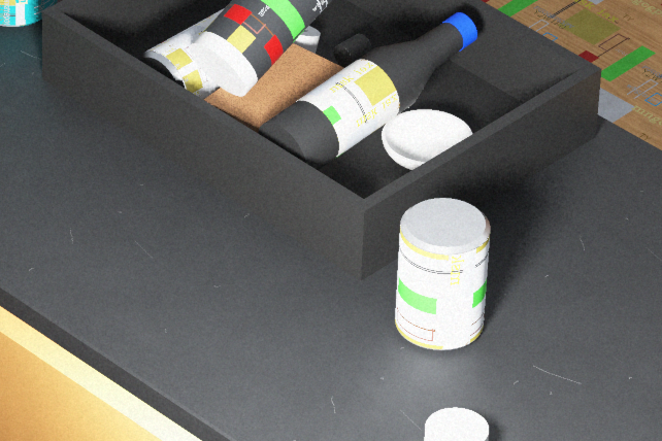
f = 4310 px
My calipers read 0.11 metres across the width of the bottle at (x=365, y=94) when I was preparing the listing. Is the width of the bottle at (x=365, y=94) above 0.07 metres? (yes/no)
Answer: yes
